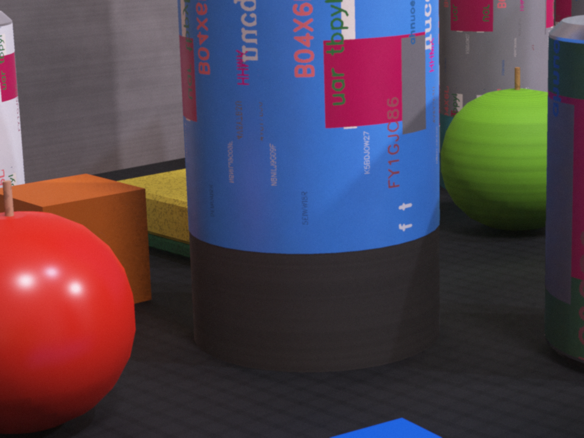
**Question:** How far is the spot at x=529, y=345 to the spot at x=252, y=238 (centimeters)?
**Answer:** 10.4 cm.

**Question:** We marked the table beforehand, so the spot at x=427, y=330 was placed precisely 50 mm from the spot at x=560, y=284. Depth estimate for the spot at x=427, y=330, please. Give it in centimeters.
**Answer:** 44.7 cm.

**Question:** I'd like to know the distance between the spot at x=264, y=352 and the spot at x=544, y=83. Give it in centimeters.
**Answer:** 31.2 cm.

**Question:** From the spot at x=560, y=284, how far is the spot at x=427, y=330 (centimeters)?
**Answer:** 5 cm.

